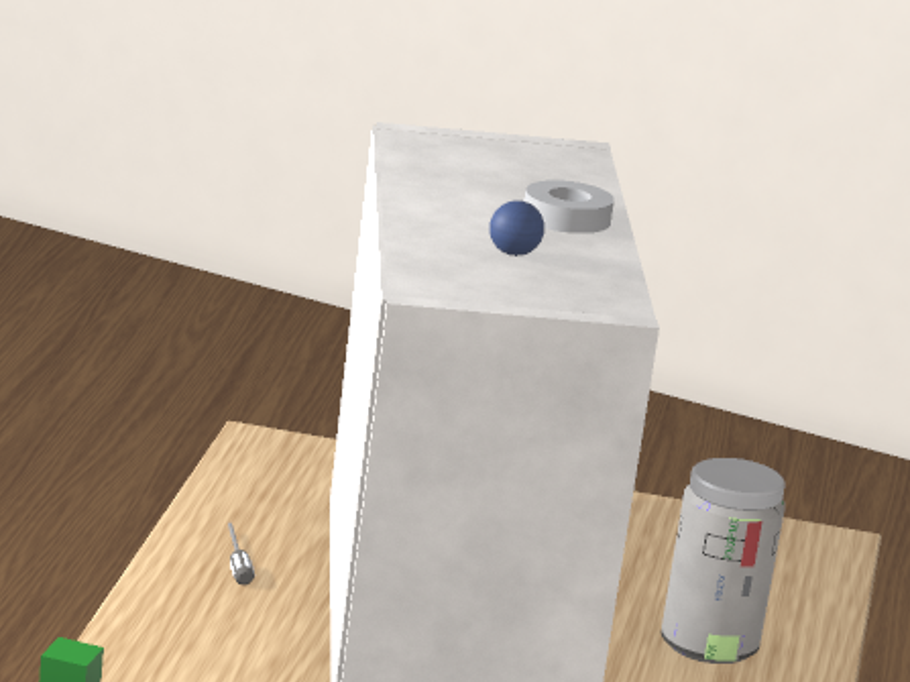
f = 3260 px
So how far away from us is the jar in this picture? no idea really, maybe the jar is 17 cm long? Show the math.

Physical size ≈ 15.8 cm
Edge pixels: (707, 662), (740, 461)
Apparent size = sqrt((740 - 707)^2 + (662 - 461)^2) = 204 px
Depth = focal length * physical size / apparent size = 3260 * 15.8 / 204 = 252.5 cm
